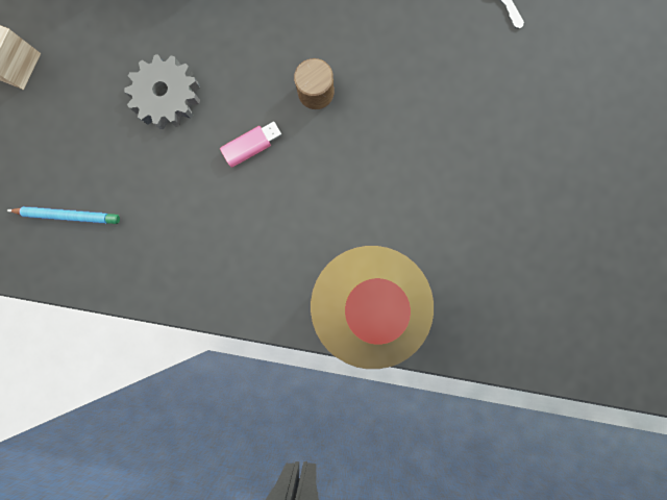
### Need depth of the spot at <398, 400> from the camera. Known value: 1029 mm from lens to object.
1029 mm

